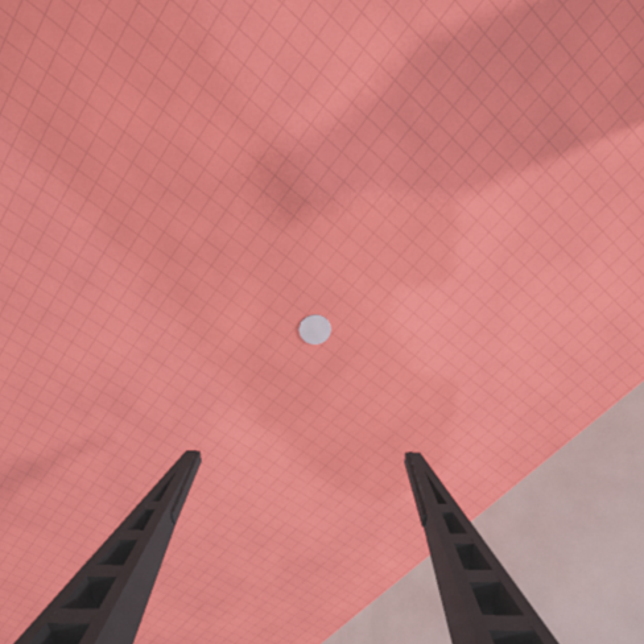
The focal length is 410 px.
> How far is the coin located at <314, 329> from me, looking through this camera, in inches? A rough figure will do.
9 inches
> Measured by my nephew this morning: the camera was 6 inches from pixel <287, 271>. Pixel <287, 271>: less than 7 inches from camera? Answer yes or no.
yes
